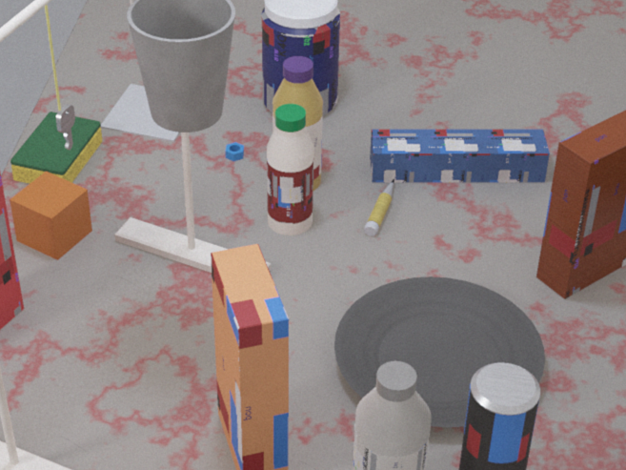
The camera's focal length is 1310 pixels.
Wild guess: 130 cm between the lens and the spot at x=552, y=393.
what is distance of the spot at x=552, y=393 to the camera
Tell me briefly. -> Relative to the camera, the spot at x=552, y=393 sits at a depth of 117.3 cm.
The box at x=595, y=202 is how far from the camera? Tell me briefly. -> The range from the camera to the box at x=595, y=202 is 120 cm.
